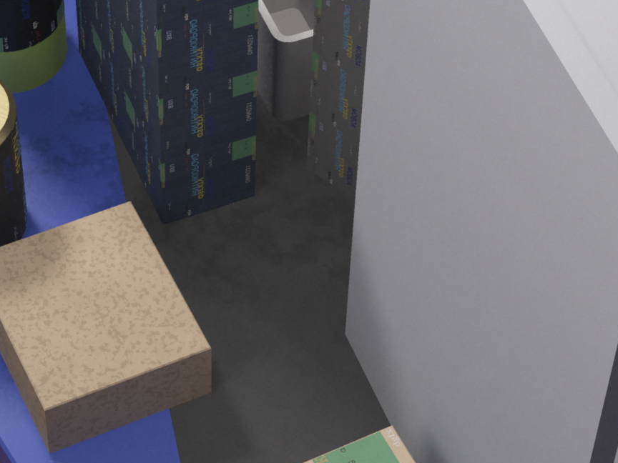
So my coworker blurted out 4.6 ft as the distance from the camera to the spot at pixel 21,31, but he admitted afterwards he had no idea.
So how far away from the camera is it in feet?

Roughly 4.9 ft from the viewpoint.

